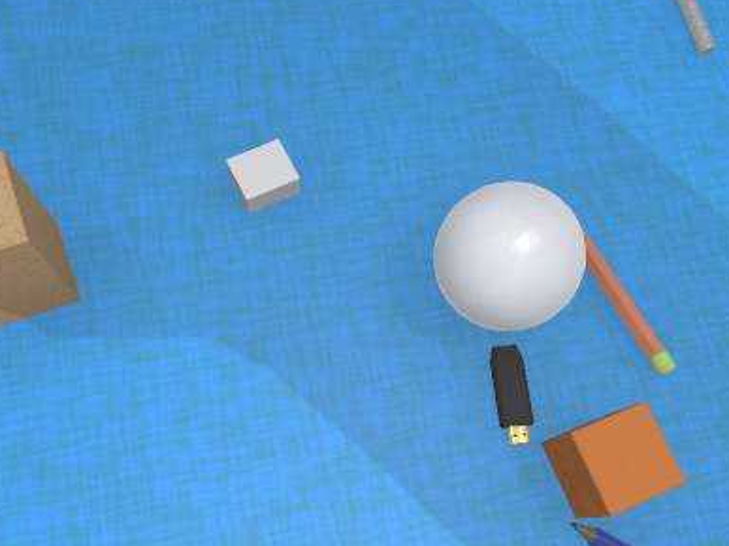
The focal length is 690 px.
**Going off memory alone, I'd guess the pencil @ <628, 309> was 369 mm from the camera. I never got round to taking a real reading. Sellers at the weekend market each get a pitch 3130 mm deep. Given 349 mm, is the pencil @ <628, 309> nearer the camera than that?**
yes

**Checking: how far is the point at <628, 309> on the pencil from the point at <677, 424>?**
They're about 51 mm apart.

